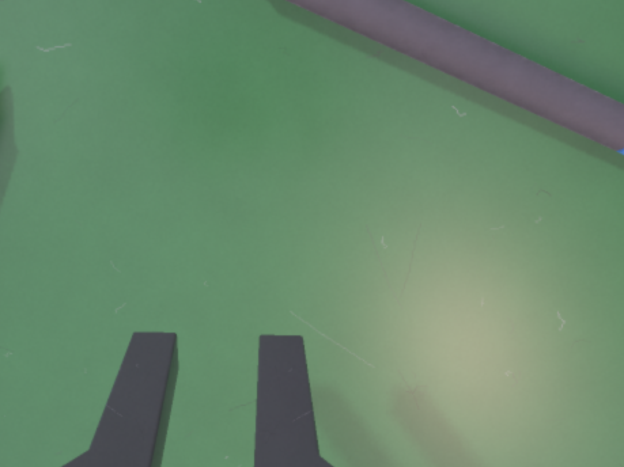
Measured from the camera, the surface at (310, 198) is 19.4 centimeters away.
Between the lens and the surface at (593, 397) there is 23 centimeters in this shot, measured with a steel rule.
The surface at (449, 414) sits 23.3 centimeters from the camera.
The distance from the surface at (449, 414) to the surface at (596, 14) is 12.4 centimeters.
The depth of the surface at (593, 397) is 23 centimeters.
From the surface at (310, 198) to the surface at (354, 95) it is 3 centimeters.
